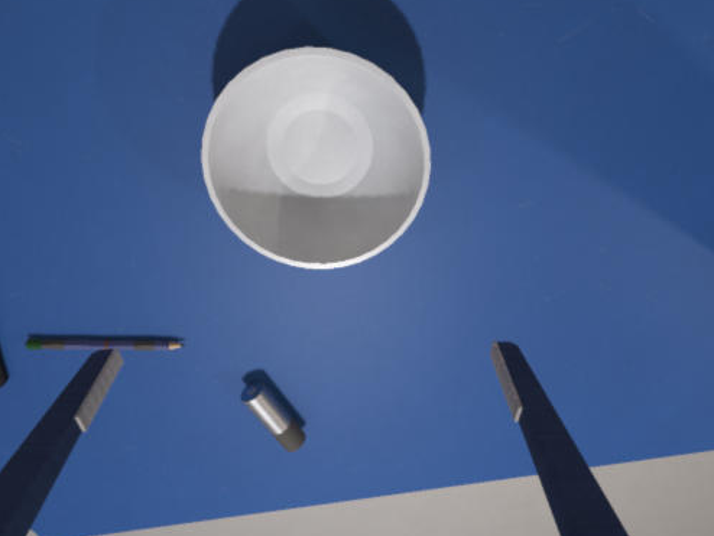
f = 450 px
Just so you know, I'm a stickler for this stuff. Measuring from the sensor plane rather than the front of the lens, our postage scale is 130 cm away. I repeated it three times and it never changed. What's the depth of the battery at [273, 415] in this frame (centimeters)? 36 cm
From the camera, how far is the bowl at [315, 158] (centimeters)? 26 cm
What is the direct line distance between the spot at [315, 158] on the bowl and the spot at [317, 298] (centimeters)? 10 cm
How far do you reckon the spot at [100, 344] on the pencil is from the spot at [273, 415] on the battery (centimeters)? 14 cm
